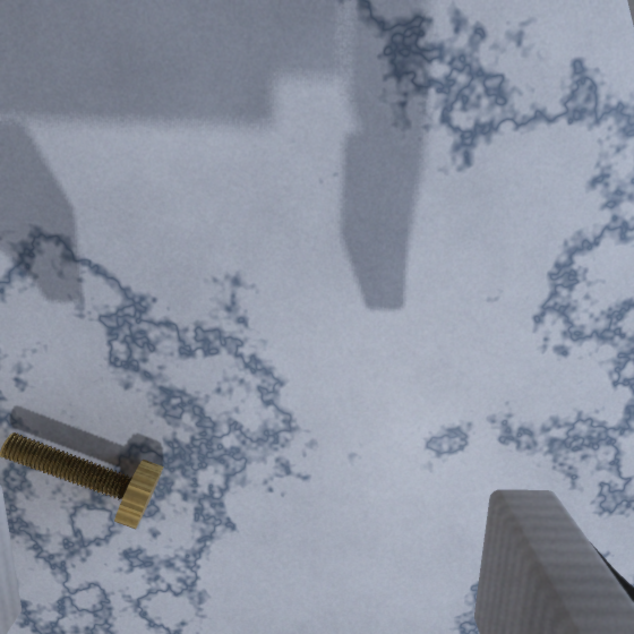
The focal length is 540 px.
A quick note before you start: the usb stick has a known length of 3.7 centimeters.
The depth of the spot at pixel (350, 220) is 15 centimeters.
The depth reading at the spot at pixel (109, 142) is 14.4 centimeters.
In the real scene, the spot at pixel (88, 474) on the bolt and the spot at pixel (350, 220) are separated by 10.7 centimeters, point to point.
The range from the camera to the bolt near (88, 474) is 15.8 centimeters.
